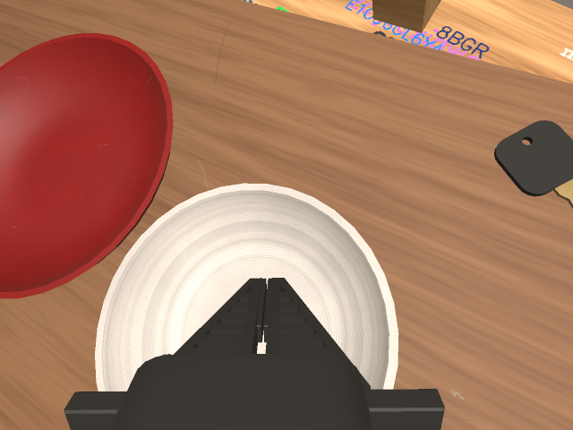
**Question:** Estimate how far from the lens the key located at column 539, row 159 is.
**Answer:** 6.2 inches

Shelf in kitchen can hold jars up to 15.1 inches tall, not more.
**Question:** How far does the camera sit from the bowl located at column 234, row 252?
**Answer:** 6.8 inches

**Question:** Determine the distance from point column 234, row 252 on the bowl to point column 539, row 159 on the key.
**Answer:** 5.3 inches

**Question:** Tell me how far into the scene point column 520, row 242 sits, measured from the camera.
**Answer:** 6 inches

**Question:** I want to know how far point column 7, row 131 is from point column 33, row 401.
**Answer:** 5.9 inches

